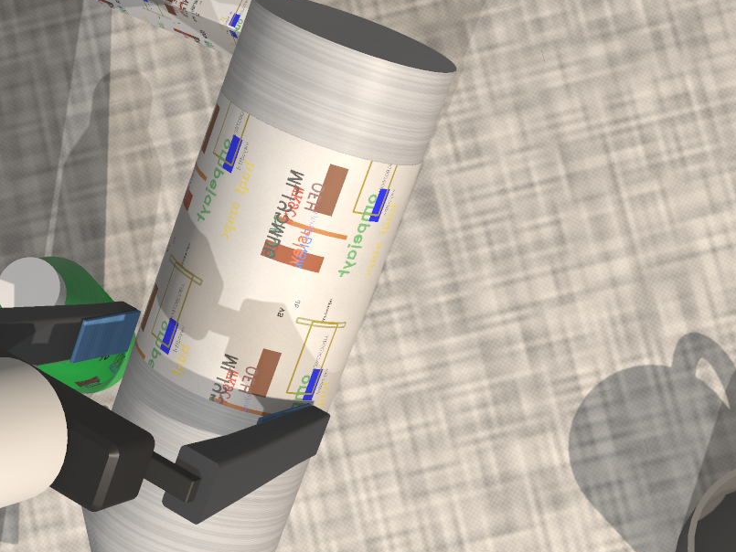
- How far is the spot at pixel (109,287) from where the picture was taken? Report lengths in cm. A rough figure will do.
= 104
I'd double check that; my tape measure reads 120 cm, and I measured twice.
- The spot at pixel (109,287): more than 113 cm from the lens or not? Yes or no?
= yes
